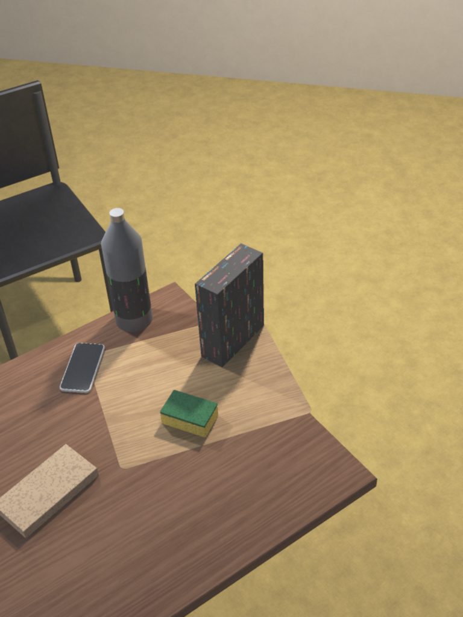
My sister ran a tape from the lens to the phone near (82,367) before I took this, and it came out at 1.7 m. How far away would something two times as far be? 3.4 m
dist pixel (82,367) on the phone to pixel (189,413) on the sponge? 0.28 m
